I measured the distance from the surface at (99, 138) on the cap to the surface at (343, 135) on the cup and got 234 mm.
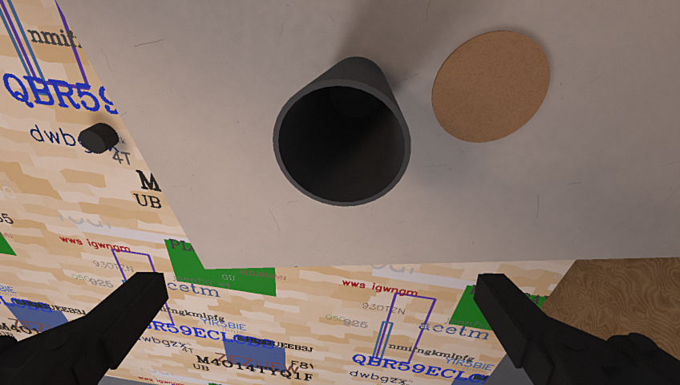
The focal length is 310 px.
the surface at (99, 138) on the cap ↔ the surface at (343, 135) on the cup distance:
234 mm
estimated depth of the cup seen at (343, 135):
238 mm
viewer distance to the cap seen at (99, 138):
290 mm
